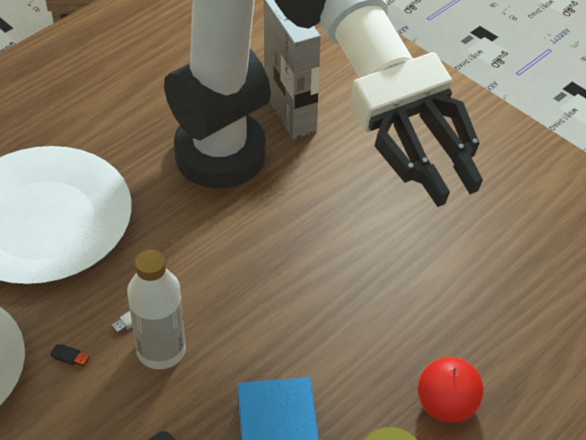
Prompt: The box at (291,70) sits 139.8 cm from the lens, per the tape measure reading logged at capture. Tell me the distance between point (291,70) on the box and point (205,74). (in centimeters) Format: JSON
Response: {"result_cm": 13.7}

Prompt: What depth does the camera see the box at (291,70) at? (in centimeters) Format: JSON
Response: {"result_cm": 139.8}

